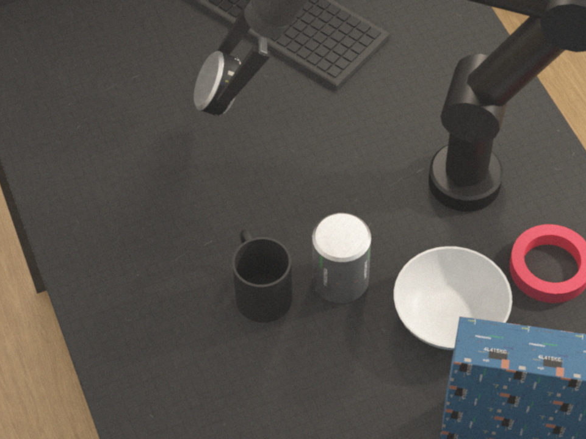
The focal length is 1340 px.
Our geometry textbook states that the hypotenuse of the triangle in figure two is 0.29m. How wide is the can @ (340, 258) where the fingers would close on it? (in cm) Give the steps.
Depth: about 169.4 cm
Edge pixels: (312, 258), (369, 258)
Size in the image = 369 - 312 = 57 px
True size = depth * size in the image / focal length = 169.4 * 57 / 1340 = 7.2 cm
